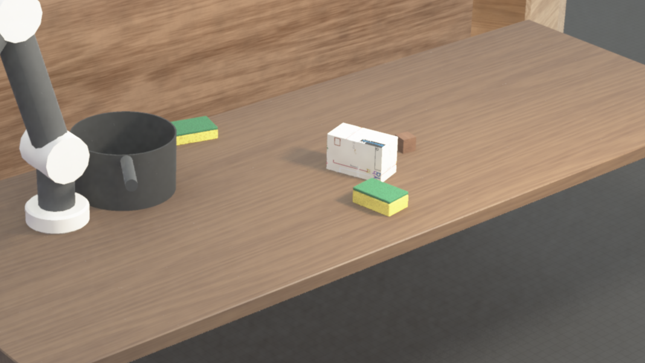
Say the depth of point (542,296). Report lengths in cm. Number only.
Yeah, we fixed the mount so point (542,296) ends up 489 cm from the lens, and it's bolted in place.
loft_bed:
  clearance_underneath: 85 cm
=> 489
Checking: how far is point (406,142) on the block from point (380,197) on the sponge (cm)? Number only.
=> 32
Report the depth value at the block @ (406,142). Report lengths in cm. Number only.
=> 400
